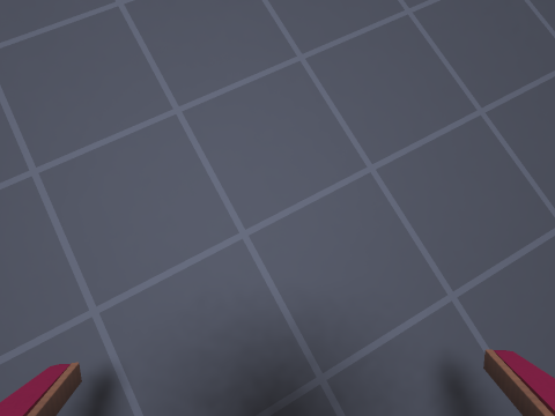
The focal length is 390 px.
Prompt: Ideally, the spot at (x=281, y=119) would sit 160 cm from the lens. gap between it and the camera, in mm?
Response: 160 mm

